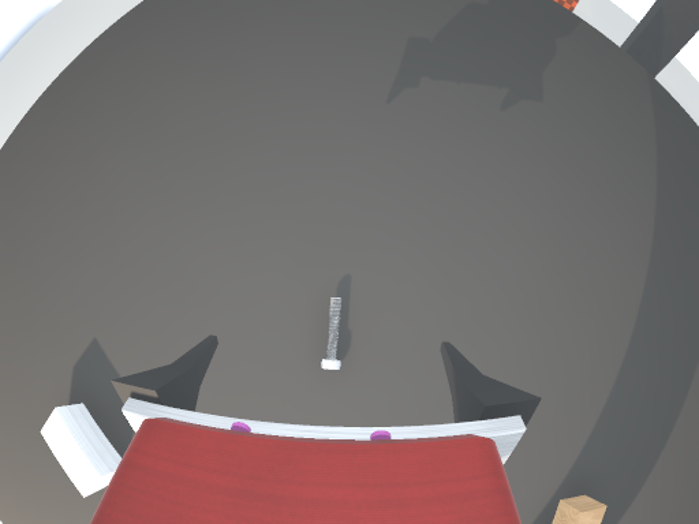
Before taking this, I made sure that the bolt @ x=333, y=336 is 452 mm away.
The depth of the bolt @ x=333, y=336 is 452 mm.
